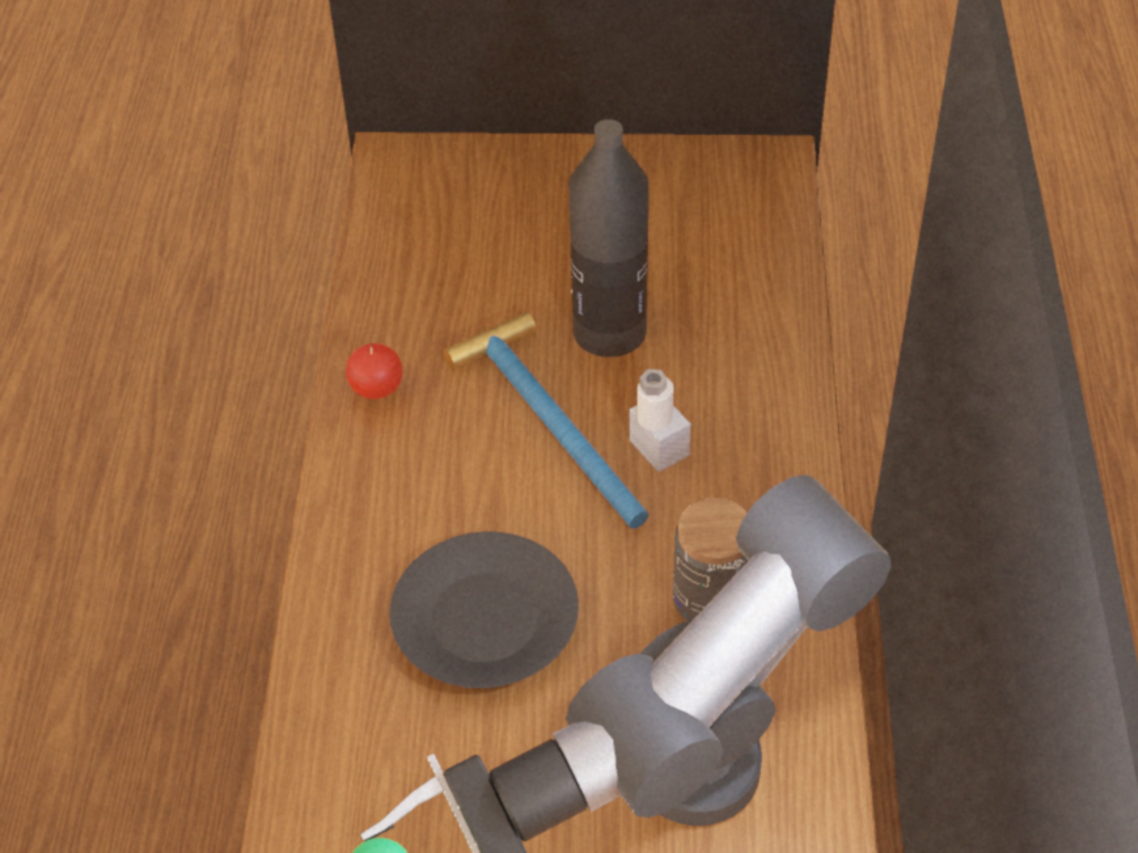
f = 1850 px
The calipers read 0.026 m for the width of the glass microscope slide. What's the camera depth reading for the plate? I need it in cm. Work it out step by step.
Physical span ≈ 19.3 cm
Edges: (390, 609), (578, 609)
Span in the image = 578 - 390 = 188 px
Distance = focal length × physical span / span in the image = 1850 × 19.3 / 188 = 189.9 cm
